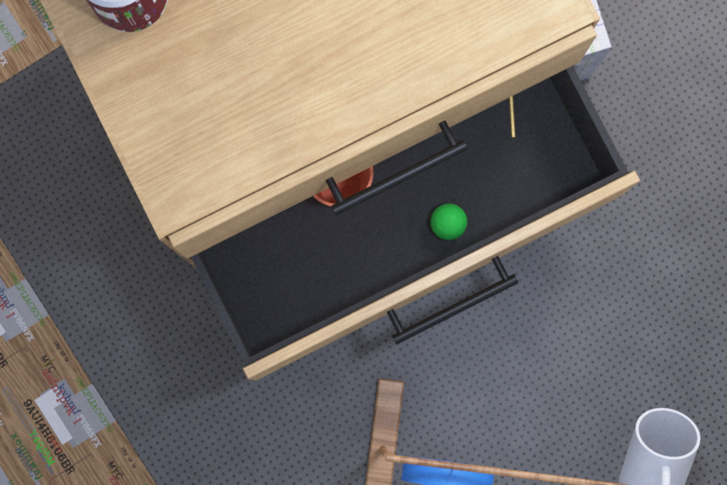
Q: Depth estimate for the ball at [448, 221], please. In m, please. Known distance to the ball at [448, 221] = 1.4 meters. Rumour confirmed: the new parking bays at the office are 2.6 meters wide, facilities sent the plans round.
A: 1.4 meters
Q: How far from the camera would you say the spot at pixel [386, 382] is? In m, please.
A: 1.52 meters
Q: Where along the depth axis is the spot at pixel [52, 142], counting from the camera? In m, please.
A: 1.55 meters
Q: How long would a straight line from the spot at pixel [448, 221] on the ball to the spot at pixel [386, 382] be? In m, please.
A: 0.19 meters
